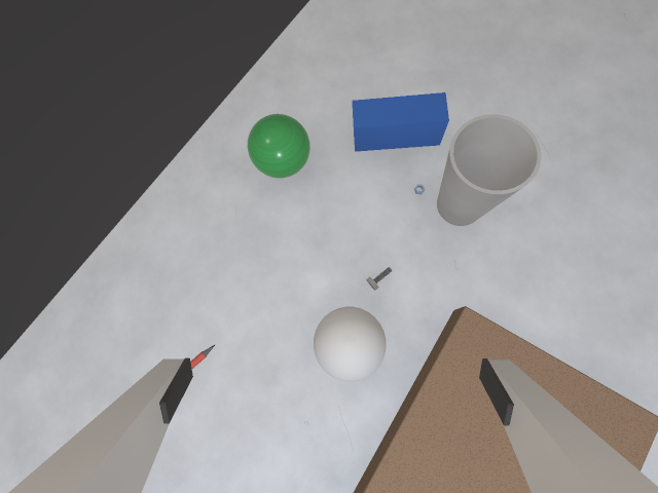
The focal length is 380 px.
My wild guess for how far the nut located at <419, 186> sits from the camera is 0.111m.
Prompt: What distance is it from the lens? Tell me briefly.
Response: I'd estimate 0.41m.

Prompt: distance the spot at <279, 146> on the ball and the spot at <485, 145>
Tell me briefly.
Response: About 0.193m apart.

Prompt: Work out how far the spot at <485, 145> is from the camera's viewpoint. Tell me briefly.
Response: The spot at <485, 145> sits about 0.336m away.

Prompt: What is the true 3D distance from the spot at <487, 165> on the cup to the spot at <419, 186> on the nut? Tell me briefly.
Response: Straight line: 0.074m.

